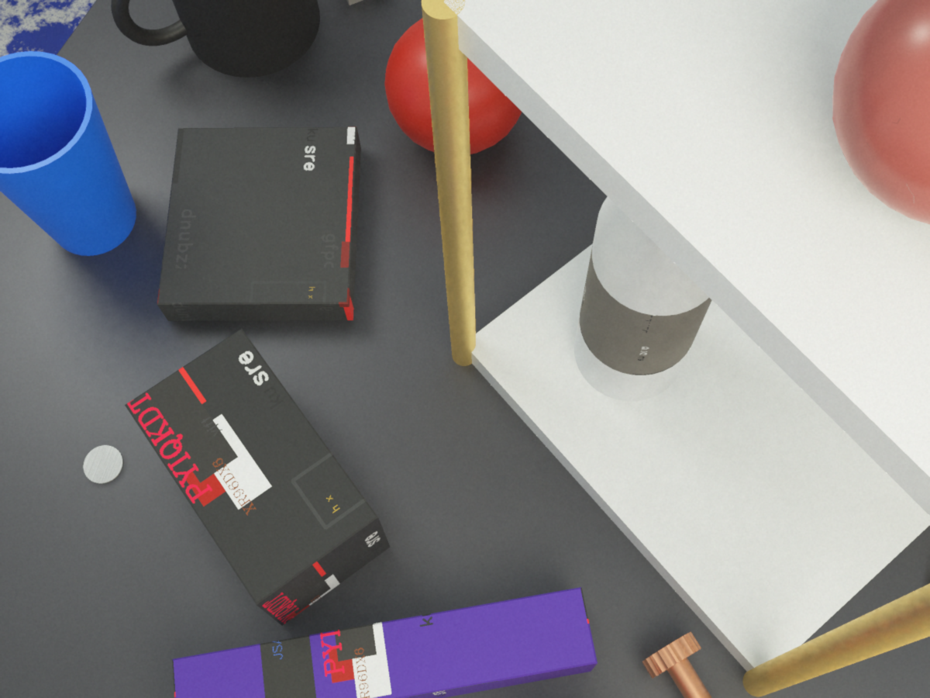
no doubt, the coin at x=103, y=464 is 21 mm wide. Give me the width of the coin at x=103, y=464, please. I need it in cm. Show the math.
True span ≈ 2.1 cm (given)
There's nothing to calculate: the width is 2.1 cm.
